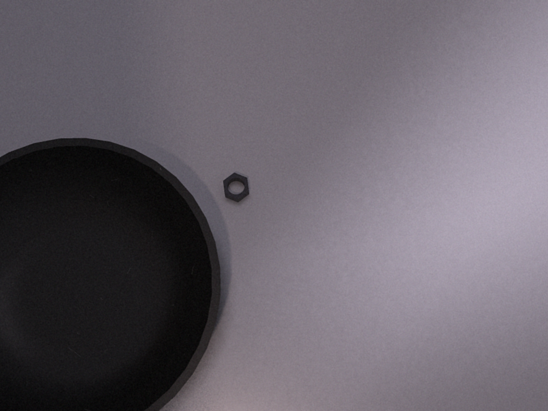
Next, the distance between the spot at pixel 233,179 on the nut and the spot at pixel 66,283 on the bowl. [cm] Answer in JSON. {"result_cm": 7.6}
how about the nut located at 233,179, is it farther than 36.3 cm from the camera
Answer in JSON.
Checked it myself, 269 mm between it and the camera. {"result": false}
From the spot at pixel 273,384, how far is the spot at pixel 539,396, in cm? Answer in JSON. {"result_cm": 10}
